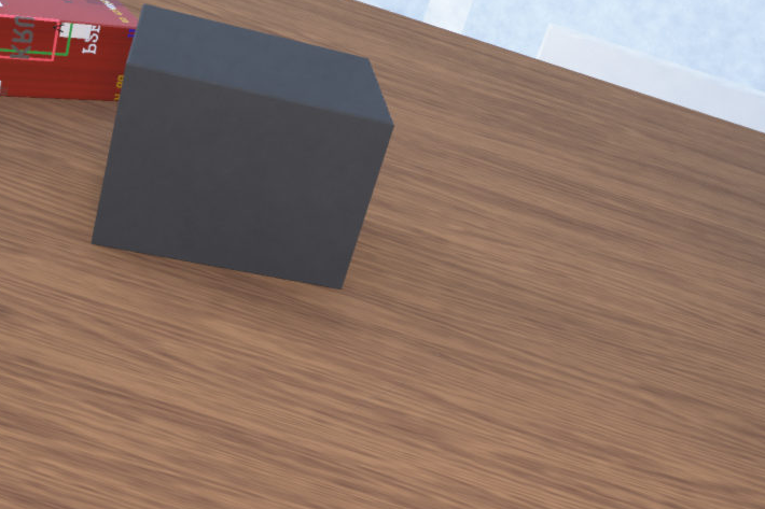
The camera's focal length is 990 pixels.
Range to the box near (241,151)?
About 370 mm
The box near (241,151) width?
About 100 mm
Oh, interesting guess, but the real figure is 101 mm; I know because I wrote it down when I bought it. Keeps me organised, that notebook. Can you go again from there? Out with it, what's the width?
101 mm
